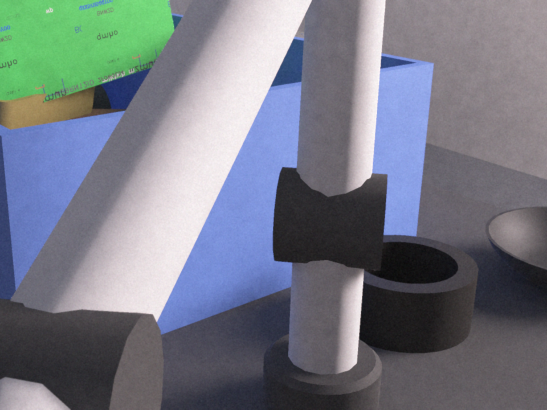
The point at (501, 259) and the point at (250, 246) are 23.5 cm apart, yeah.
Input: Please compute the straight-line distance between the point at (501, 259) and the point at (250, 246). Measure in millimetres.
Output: 235 millimetres
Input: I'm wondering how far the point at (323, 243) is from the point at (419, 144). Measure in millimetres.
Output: Approx. 293 millimetres
